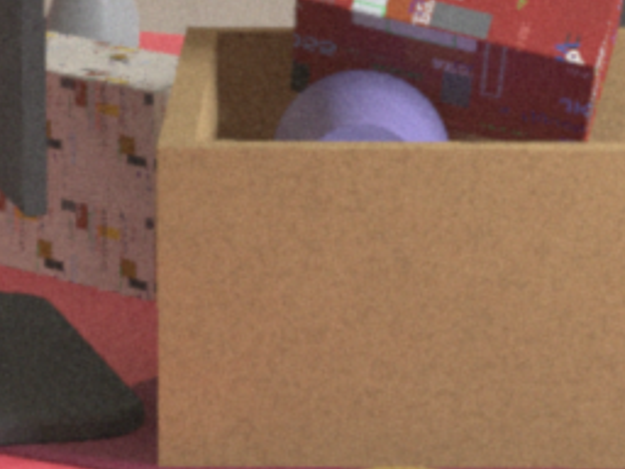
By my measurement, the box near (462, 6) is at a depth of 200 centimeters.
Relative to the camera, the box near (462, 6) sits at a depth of 200 centimeters.
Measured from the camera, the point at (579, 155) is 184 centimeters away.
